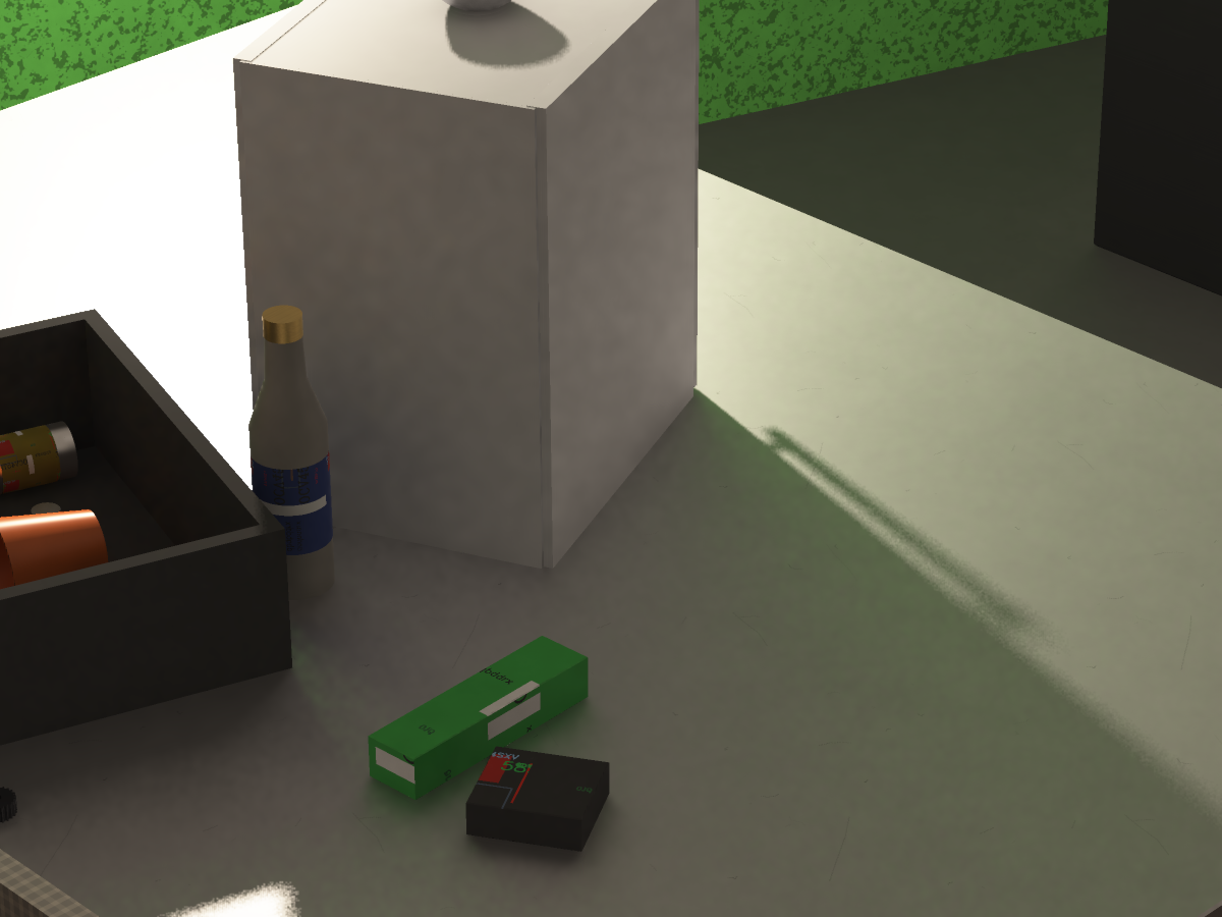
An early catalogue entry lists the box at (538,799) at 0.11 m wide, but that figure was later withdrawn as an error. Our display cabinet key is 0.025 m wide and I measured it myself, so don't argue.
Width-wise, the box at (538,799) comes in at 0.09 m.
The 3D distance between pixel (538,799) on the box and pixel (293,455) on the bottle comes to 0.38 m.
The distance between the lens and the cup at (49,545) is 2.93 m.
